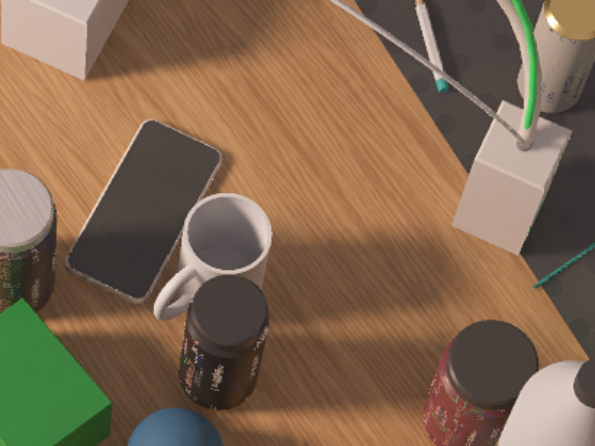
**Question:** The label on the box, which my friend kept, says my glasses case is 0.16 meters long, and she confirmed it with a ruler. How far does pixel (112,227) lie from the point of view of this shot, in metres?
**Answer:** 2.23 meters

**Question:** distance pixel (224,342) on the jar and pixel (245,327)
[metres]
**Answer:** 0.02 meters

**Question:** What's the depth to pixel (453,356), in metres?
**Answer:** 2.09 meters

